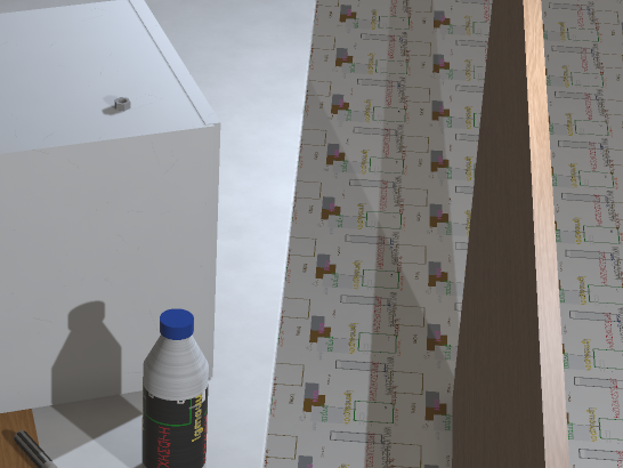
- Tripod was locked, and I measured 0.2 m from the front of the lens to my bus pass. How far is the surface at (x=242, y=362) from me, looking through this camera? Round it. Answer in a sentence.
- In camera coordinates, the surface at (x=242, y=362) has a depth of 2.3 m.
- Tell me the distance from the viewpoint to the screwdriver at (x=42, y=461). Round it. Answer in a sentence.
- Relative to the camera, the screwdriver at (x=42, y=461) sits at a depth of 2.1 m.
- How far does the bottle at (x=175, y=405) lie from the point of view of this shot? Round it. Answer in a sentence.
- Seen from the camera, the bottle at (x=175, y=405) lies at a depth of 2.1 m.
